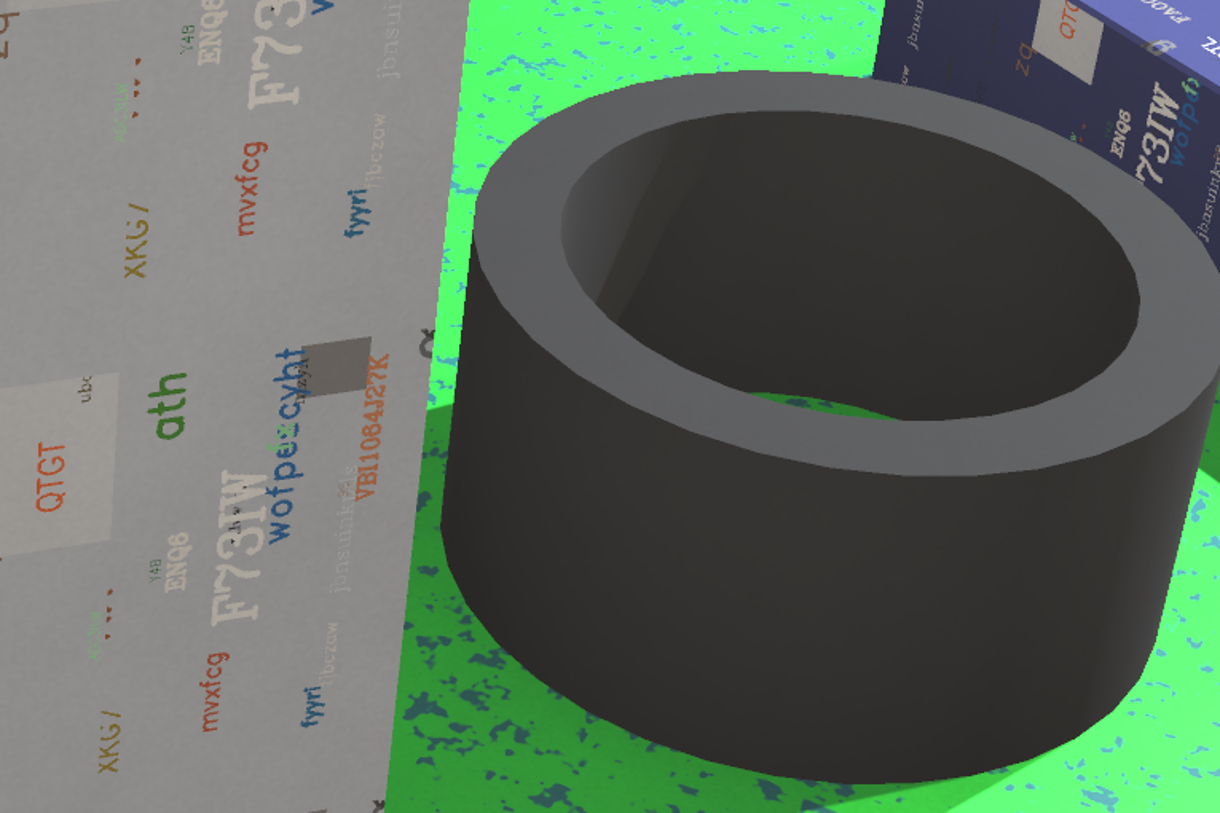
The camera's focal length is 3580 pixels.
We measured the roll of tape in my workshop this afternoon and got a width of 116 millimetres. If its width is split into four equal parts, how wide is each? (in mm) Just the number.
29
